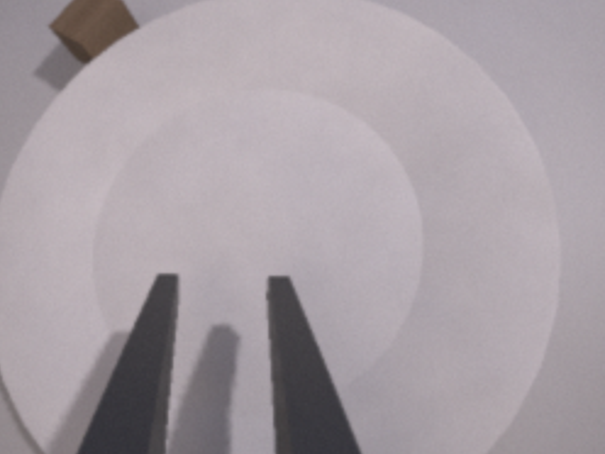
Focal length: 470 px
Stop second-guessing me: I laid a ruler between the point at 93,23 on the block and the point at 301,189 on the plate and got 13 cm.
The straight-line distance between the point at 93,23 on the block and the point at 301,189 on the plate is 13 cm.
